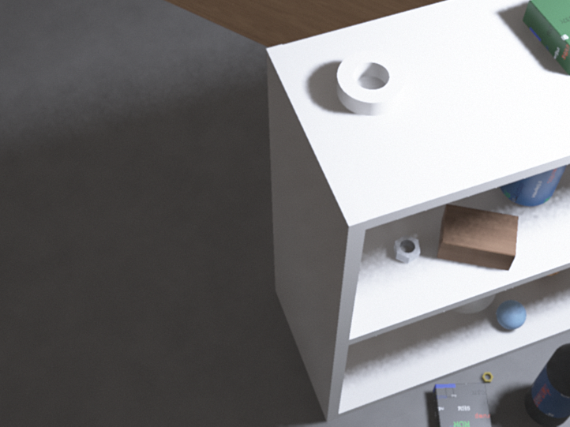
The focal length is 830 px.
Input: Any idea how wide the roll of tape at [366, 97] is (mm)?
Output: 57 mm
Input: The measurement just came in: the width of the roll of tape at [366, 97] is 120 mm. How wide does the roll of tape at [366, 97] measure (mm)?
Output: 120 mm
